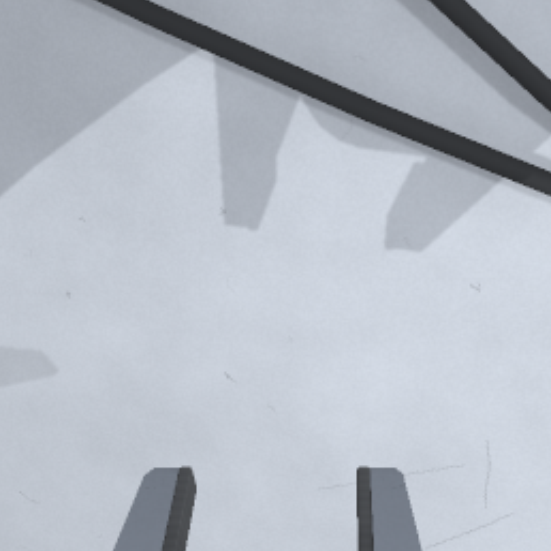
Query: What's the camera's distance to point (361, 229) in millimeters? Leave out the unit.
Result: 134
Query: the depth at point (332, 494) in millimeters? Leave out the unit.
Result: 161
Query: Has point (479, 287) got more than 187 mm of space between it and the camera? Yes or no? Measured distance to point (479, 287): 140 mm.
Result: No
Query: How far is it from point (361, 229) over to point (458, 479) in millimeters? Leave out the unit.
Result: 69
